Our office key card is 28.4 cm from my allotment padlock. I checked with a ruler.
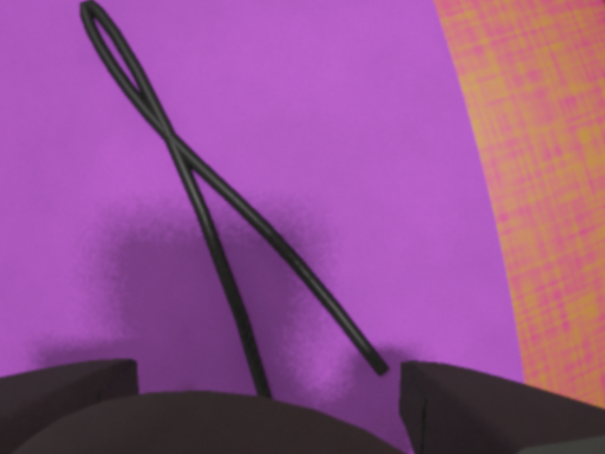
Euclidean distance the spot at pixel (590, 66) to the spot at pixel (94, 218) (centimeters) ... 19.5
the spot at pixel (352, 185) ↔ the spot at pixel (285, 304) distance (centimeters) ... 4.6
